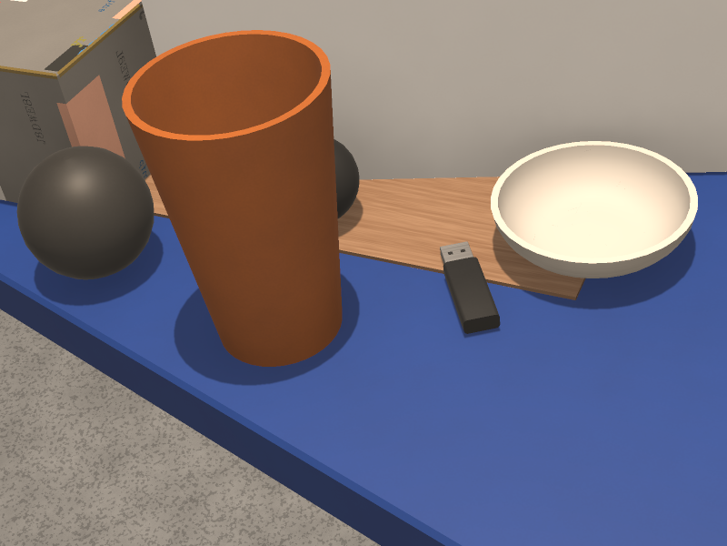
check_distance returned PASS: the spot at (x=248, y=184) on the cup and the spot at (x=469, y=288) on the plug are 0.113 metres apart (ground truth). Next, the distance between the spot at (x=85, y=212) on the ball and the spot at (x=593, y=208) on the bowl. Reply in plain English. Between the spot at (x=85, y=212) on the ball and the spot at (x=593, y=208) on the bowl, the distance is 0.21 metres.
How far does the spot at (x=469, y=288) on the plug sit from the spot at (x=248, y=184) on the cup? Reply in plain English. A straight line from the spot at (x=248, y=184) on the cup to the spot at (x=469, y=288) on the plug would be 0.113 metres long.
